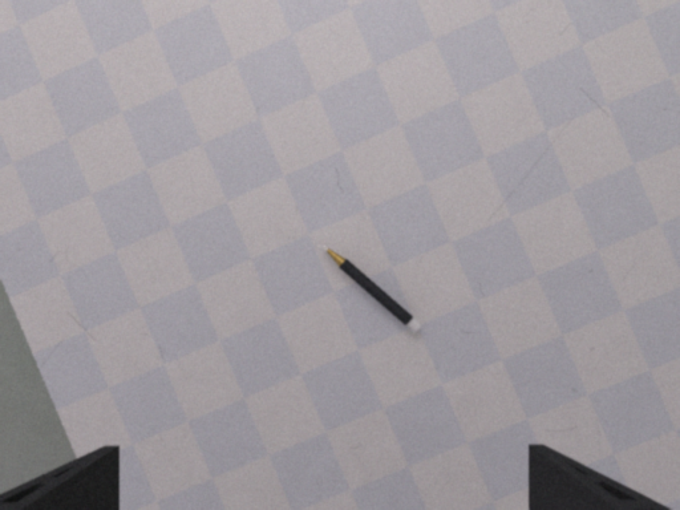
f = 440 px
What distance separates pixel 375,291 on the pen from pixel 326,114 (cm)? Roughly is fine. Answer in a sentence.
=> In the real scene, pixel 375,291 on the pen and pixel 326,114 are separated by 13 cm, point to point.
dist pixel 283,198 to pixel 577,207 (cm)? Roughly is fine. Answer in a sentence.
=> As the crow flies, pixel 283,198 to pixel 577,207 is 20 cm.
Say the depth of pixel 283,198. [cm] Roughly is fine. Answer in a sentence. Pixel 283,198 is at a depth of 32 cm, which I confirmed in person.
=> Relative to the camera, pixel 283,198 sits at a depth of 32 cm.
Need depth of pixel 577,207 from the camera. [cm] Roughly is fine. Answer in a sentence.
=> Pixel 577,207 is at a depth of 31 cm.
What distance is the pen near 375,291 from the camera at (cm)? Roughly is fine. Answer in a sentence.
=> Along the camera's viewing axis, the pen near 375,291 is 31 cm out.
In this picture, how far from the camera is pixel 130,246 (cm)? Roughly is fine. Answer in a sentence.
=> Pixel 130,246 is at a depth of 33 cm.
